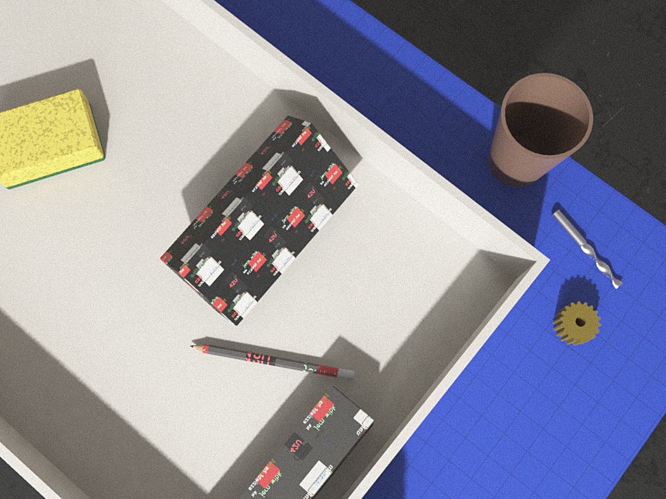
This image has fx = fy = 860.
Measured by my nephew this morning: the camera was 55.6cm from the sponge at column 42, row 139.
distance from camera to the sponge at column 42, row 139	55.6cm
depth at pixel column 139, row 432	53.9cm
